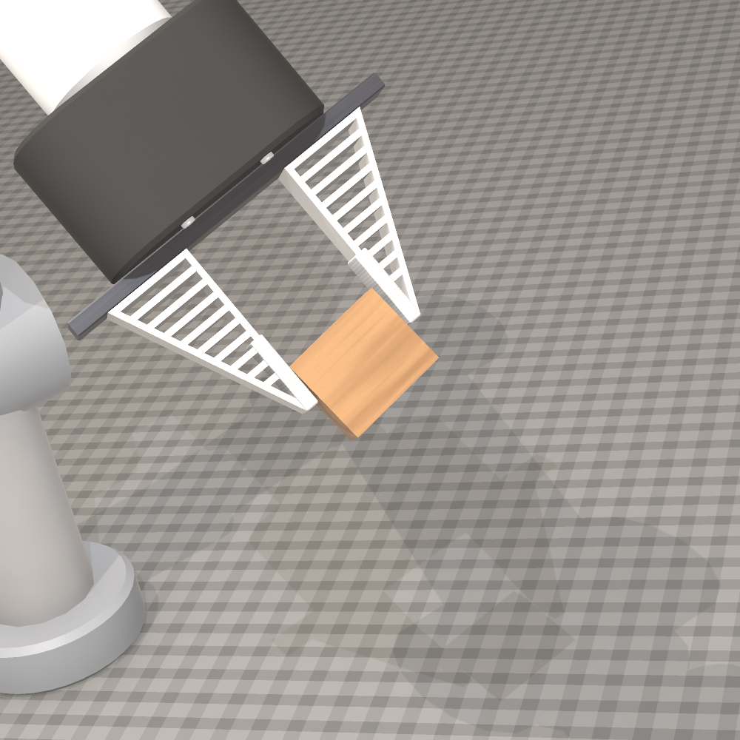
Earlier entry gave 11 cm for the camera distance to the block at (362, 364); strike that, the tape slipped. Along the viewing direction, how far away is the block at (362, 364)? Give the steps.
Actual span ≈ 4.1 cm
Opposite edges: (318, 406), (405, 322)
Apparent span = √((405 − 318)² + (406 − 322)²) = 121 px
Focal length ≈ 1820 px
Distance from the camera = focal length × actual span / apparent span = 1820 × 4.1 / 121 = 61.7 cm
